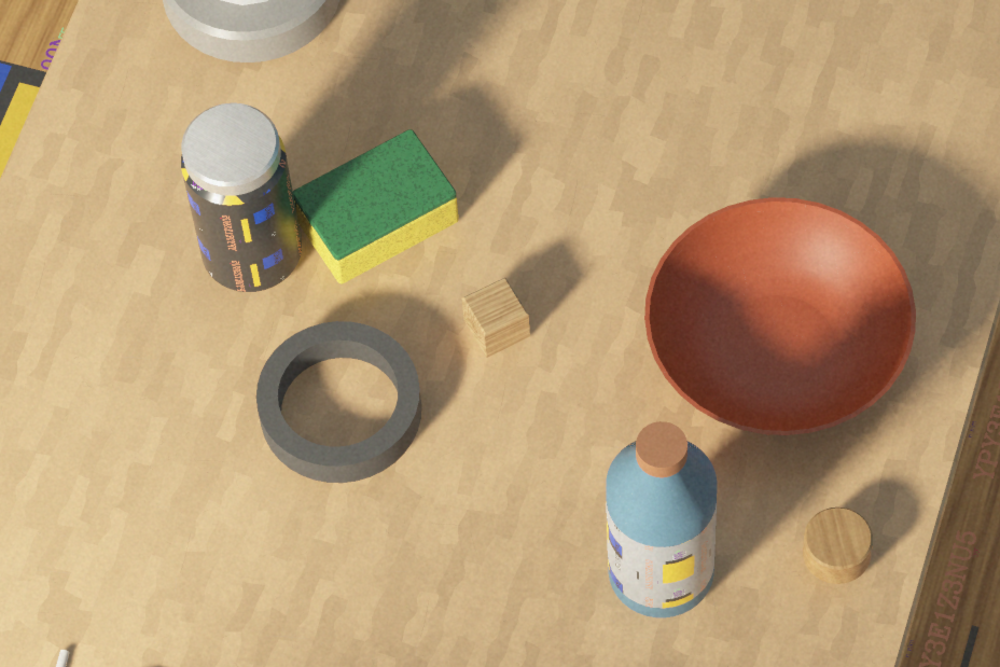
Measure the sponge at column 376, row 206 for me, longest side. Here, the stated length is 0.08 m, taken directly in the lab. 0.08 m.
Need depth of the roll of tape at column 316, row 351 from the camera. 1.88 m.
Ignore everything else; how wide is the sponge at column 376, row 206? 0.06 m.
